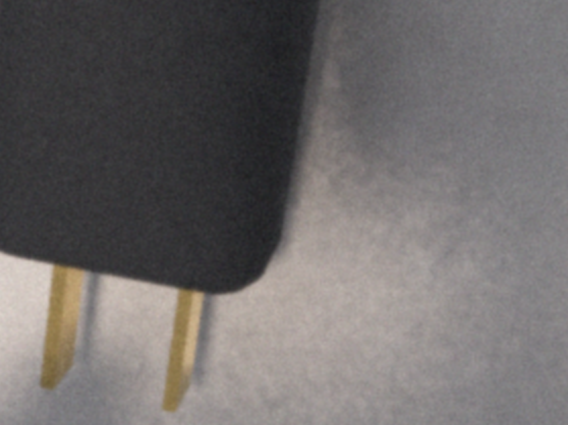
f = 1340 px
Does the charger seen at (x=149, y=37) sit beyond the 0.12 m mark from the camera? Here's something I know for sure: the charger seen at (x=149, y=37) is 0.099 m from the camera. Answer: No
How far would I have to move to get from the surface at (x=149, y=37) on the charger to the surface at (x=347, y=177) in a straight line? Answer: I get 0.026 m.
